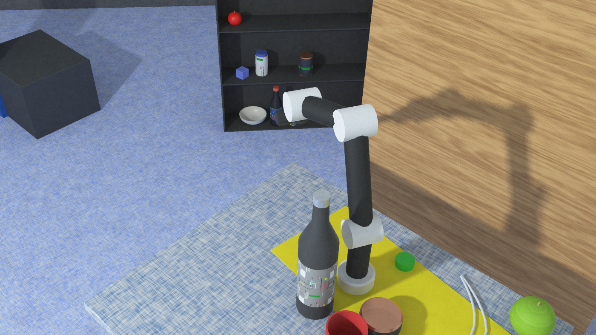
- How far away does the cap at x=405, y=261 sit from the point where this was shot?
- 129.1 cm.
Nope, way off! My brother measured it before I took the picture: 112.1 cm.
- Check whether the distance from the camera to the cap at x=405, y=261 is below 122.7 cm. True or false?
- True.
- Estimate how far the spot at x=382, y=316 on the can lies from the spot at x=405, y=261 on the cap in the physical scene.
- 14.9 cm.
